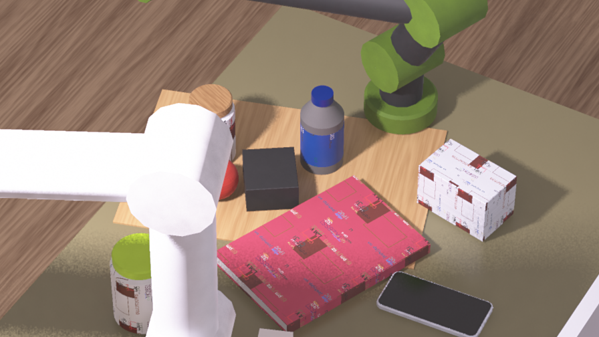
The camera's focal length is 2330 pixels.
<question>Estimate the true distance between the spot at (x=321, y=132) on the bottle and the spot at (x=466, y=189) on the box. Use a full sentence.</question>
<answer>The straight-line distance between the spot at (x=321, y=132) on the bottle and the spot at (x=466, y=189) on the box is 0.21 meters.</answer>
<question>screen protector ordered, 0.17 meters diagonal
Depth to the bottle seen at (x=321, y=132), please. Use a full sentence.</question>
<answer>The distance from the camera to the bottle seen at (x=321, y=132) is 3.14 meters.</answer>
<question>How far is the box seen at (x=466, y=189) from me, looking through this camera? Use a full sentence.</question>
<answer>The camera is separated from the box seen at (x=466, y=189) by 3.08 meters.</answer>
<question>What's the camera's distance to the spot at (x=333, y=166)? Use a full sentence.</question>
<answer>The depth of the spot at (x=333, y=166) is 3.2 meters.</answer>
